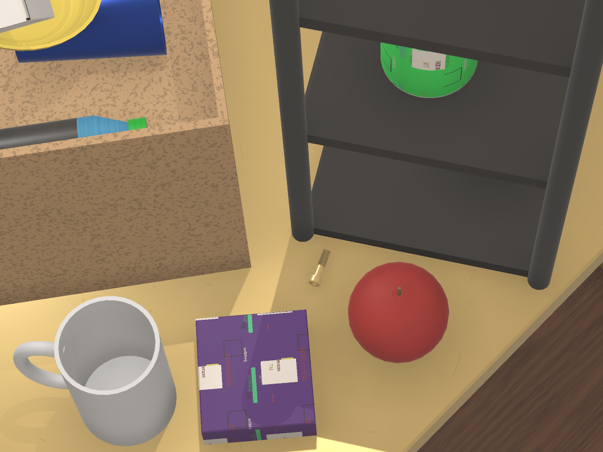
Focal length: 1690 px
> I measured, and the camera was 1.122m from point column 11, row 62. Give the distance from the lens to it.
The distance from the camera to point column 11, row 62 is 1.122m.
